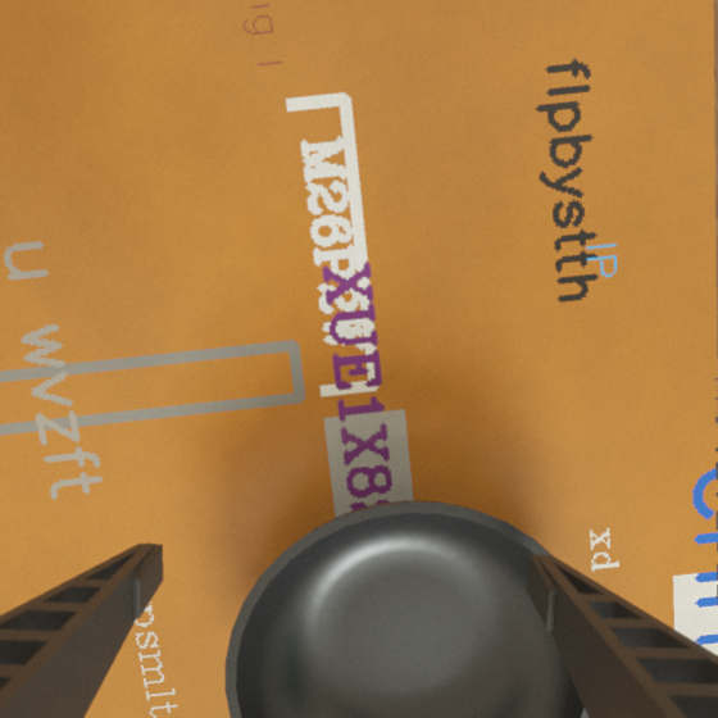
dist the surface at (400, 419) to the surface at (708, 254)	10cm.
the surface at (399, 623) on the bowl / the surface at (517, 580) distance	3.9cm.
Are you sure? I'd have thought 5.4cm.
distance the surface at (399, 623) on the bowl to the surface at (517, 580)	3.9cm.
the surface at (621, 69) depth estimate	15.9cm.
